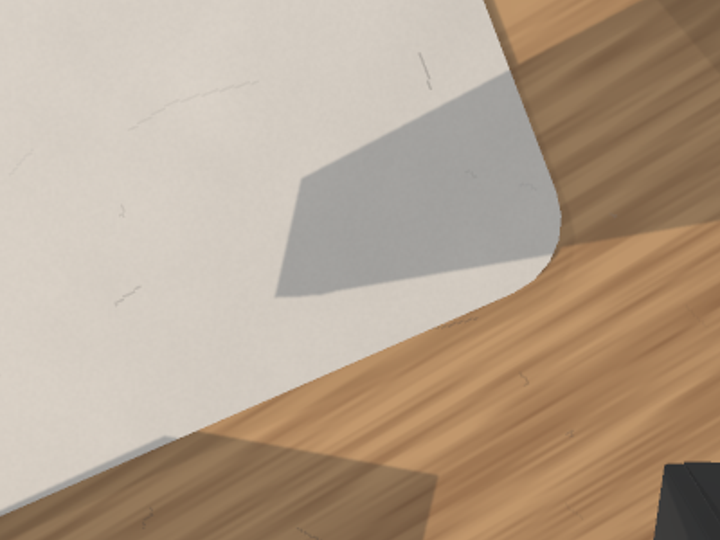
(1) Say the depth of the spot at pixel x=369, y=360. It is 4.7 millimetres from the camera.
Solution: That 4.7 millimetres doesn't fit this picture. I'd estimate 188 millimetres.
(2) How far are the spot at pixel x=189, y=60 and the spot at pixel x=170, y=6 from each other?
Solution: 9 millimetres.
